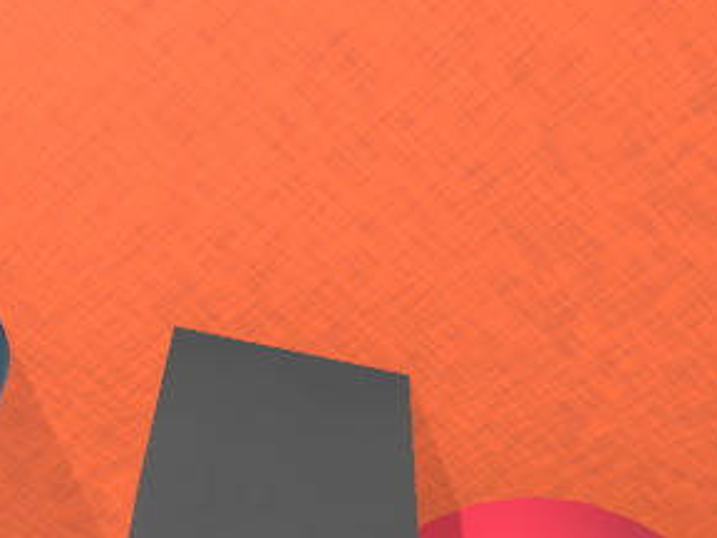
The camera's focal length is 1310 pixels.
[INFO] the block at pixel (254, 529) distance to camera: 296 millimetres
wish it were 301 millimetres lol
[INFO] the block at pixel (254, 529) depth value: 296 millimetres
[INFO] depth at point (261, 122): 319 millimetres
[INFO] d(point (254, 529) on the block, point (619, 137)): 128 millimetres
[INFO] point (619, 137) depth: 322 millimetres
